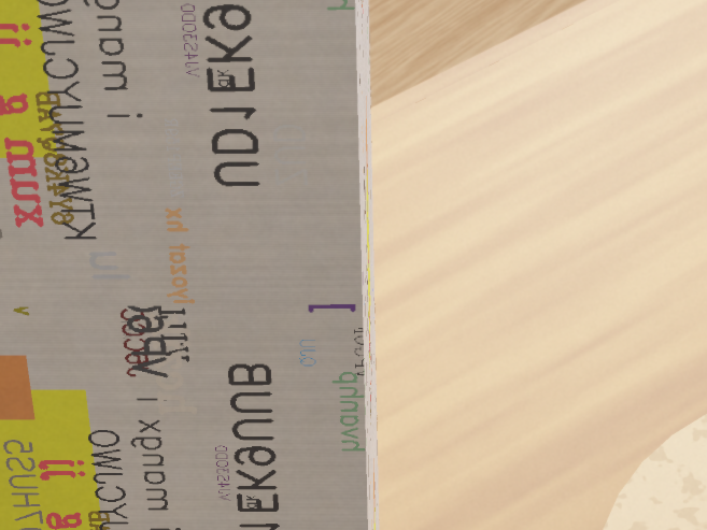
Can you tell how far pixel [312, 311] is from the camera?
270 mm
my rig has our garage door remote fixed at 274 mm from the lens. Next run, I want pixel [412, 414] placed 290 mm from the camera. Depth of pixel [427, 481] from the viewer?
435 mm
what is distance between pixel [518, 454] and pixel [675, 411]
27 mm
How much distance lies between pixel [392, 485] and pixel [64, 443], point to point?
157 mm
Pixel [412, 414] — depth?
446 mm
